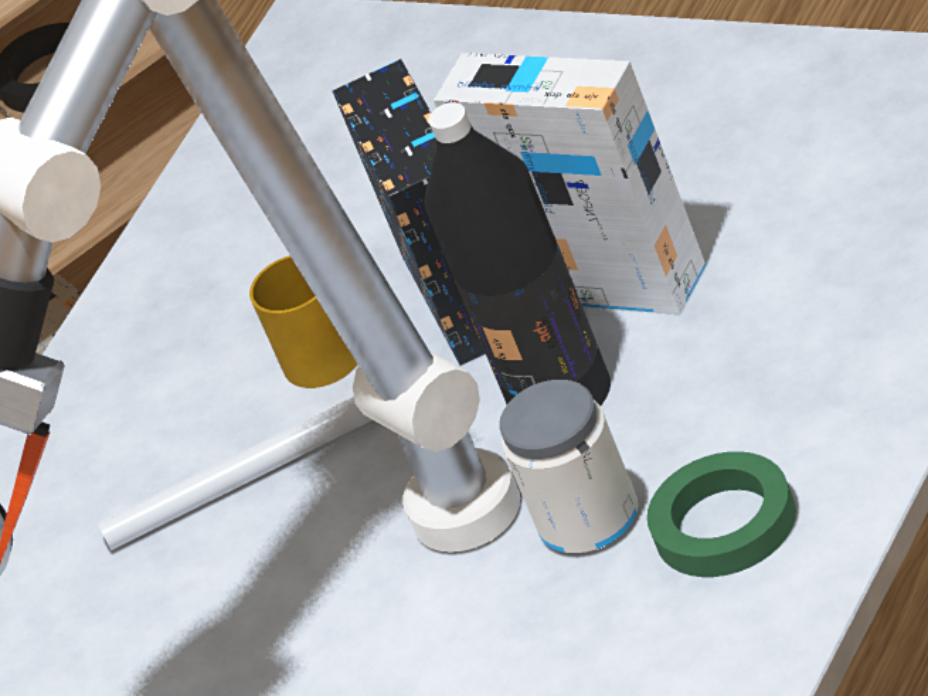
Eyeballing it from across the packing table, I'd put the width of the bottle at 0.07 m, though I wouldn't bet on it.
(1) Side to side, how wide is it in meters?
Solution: 0.09 m
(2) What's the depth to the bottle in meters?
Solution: 4.16 m
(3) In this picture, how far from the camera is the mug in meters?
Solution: 4.37 m
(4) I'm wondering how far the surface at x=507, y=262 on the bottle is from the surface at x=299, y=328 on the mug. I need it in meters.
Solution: 0.27 m
